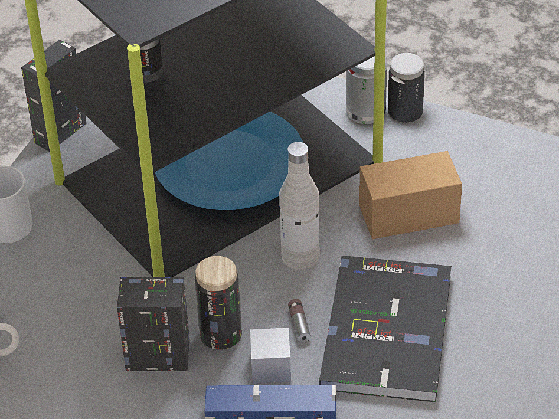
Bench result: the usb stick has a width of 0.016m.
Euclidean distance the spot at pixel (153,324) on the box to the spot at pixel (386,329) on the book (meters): 0.35
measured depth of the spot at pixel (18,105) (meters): 4.02
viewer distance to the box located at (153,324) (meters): 2.43
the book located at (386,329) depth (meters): 2.53
